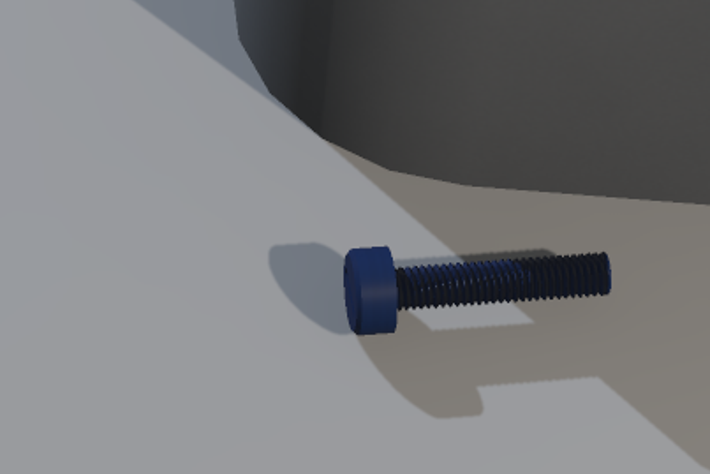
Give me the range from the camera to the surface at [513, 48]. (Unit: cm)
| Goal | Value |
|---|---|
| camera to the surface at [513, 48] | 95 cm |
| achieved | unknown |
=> ~52.8 cm
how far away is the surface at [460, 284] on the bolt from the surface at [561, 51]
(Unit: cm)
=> ~3.3 cm
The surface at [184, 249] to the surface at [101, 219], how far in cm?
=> ~1.2 cm
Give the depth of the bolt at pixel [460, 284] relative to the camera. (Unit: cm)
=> ~52.8 cm
